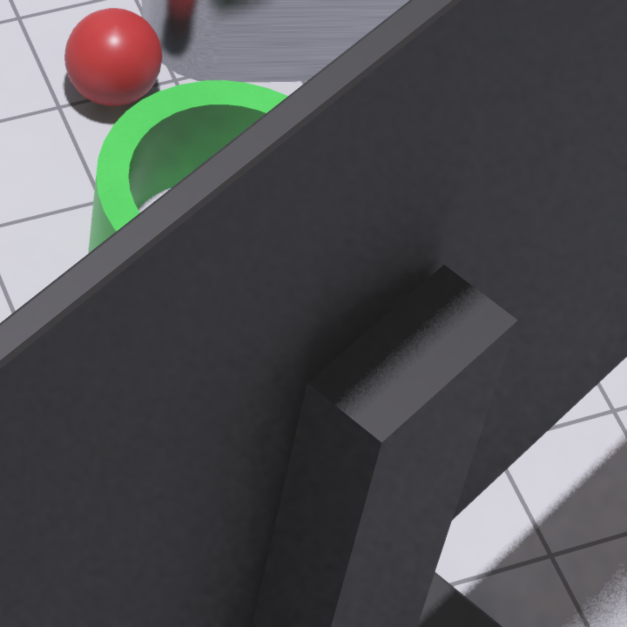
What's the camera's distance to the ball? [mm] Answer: 1065 millimetres
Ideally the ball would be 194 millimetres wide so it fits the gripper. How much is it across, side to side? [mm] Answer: 39 millimetres
